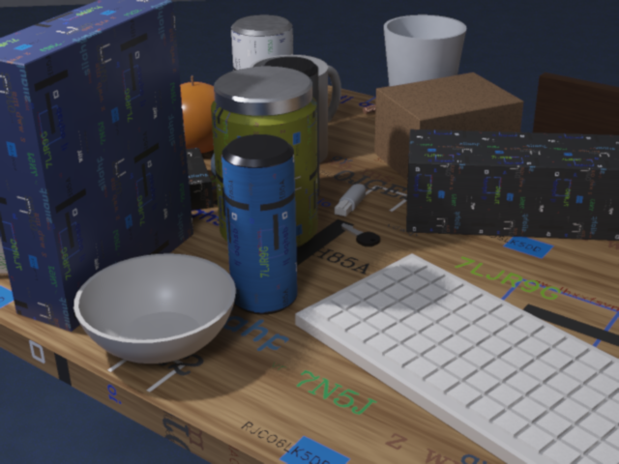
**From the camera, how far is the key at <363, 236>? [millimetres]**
805

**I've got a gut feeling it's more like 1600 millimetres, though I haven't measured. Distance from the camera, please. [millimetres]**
805

